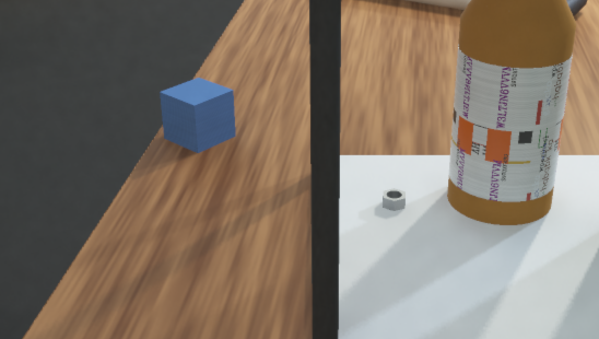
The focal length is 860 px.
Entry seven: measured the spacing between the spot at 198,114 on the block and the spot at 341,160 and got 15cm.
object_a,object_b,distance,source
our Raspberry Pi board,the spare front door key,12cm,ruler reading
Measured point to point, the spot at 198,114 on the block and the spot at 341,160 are 15cm apart.
